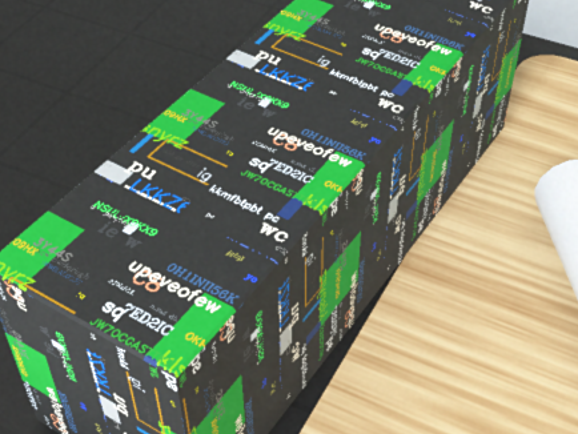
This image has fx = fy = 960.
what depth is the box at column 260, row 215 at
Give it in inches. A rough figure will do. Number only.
9
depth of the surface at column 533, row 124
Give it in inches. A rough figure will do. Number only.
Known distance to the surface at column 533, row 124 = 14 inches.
14
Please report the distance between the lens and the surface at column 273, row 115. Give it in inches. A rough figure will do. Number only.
10
